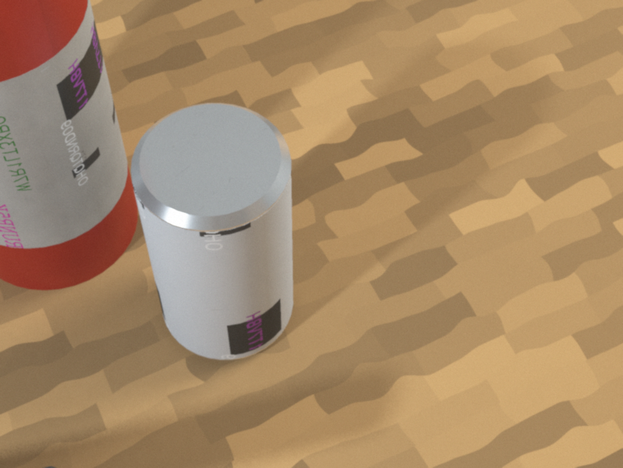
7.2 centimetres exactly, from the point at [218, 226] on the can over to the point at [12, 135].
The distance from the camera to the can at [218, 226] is 30.2 centimetres.
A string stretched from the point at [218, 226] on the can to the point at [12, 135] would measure 7.2 centimetres.
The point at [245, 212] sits 30.3 centimetres from the camera.
